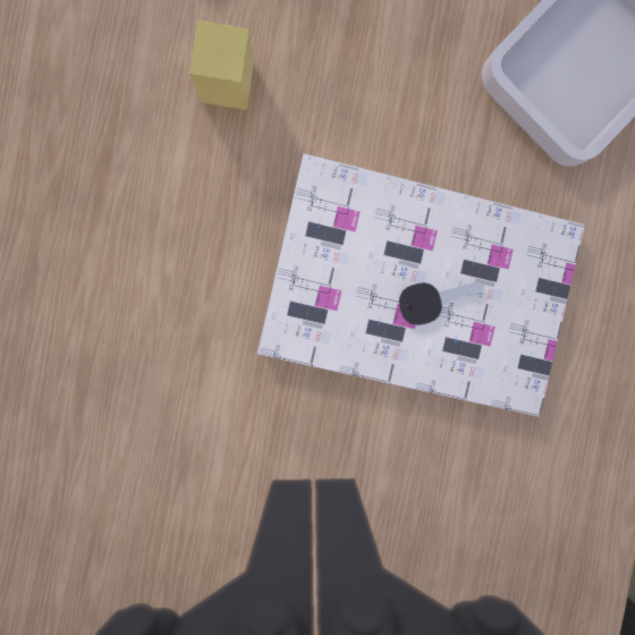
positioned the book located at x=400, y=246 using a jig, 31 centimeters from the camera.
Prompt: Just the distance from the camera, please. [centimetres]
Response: 31 centimeters.

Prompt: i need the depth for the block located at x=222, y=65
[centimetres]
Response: 27.3 centimeters.

